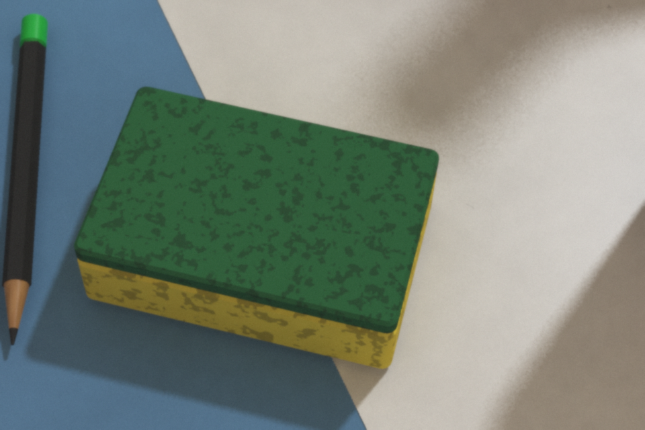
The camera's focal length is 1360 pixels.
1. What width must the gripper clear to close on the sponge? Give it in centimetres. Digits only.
6.2
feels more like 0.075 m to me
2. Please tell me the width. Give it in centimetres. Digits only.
6.2
